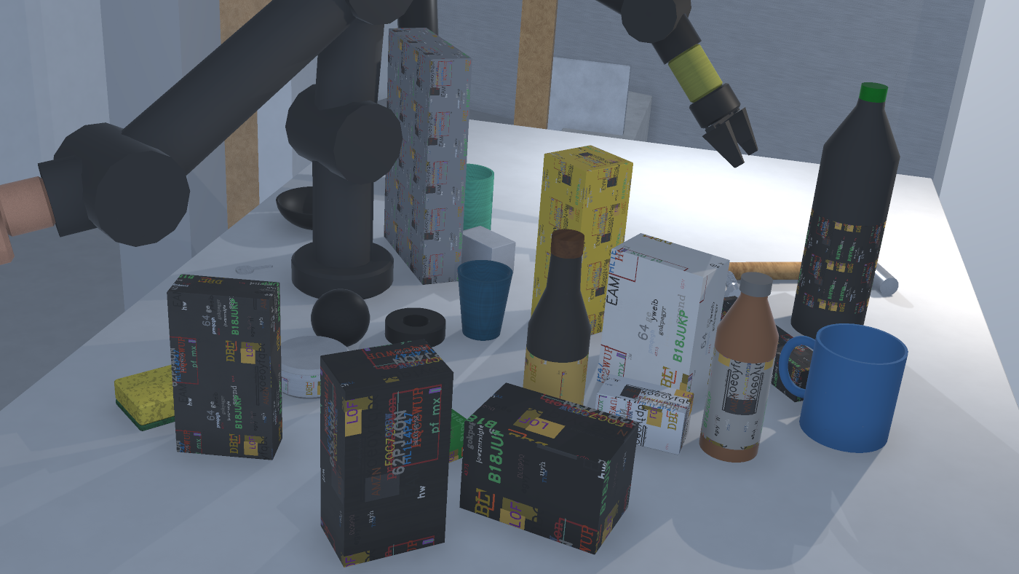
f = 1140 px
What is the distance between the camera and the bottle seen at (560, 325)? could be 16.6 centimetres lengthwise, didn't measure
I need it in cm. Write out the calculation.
Real size ~ 15.9 cm
Edge pixels: (552, 395), (569, 229)
Size in the image = sqrt((569 - 552)**2 + (395 - 229)**2) = 167 px
Distance from the camera = focal length * real size / size in the image = 1140 * 15.9 / 167 = 108.5 cm
